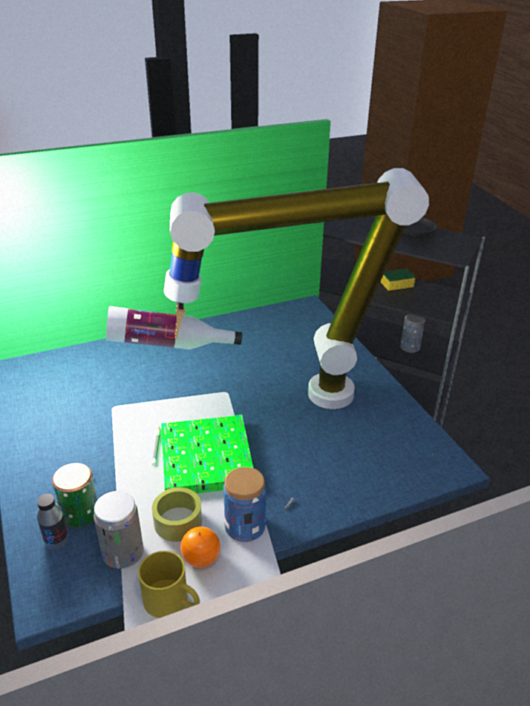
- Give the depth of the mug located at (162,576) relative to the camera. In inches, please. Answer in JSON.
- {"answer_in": 46.1}
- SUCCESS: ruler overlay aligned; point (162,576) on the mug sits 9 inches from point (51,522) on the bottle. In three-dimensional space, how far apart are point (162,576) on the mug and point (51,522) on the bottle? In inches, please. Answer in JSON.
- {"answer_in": 9}
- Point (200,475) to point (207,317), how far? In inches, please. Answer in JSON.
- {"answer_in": 26.4}
